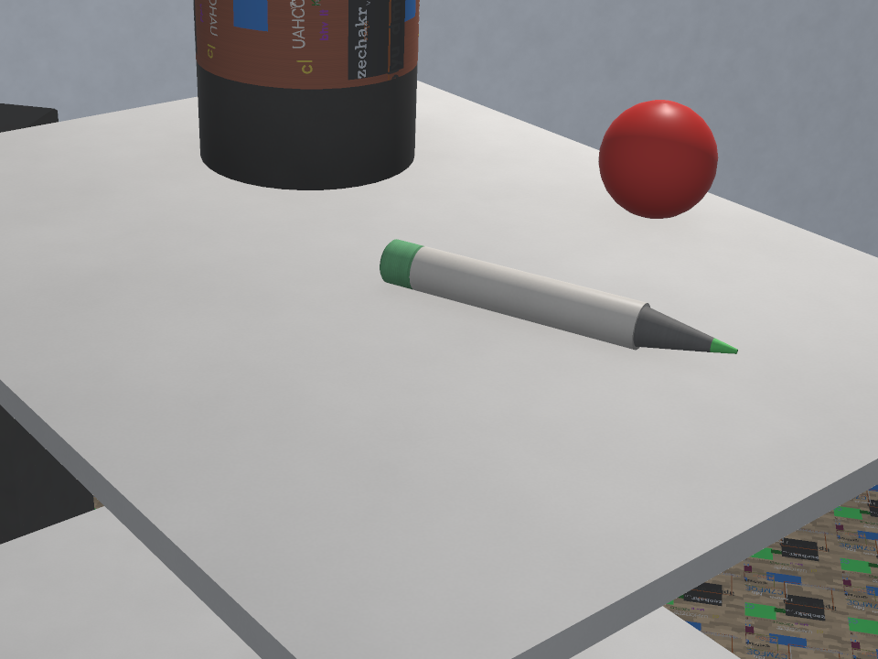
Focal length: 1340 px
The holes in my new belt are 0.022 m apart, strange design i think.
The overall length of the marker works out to 0.118 m.
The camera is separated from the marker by 0.411 m.
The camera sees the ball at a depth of 0.476 m.
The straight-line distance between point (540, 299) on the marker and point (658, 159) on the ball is 0.095 m.
